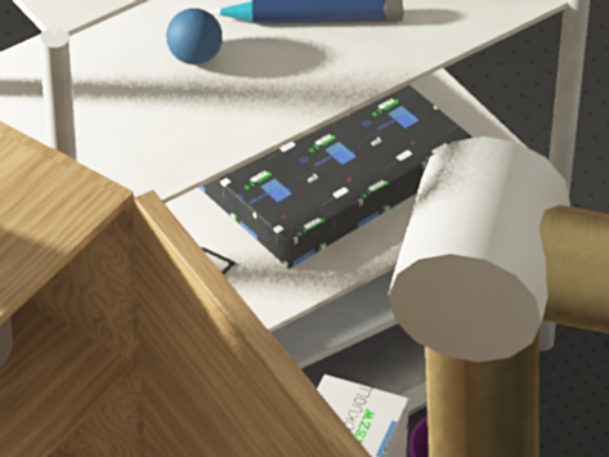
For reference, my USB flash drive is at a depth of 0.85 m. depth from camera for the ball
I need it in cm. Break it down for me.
Physical size ≈ 3.8 cm
Edges: (166, 36), (222, 36)
Apparent size = 222 - 166 = 56 px
Focal length ≈ 2960 px
Depth = focal length · physical size / apparent size = 2960 · 3.8 / 56 = 200.9 cm
